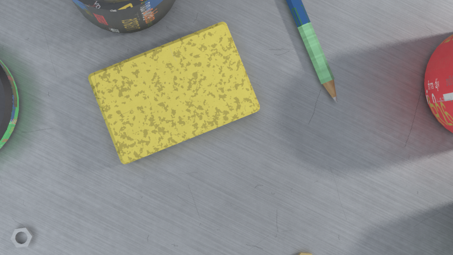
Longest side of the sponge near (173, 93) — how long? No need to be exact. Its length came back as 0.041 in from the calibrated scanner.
About 4 in, going by the photo. Is 0.041 in a typo?
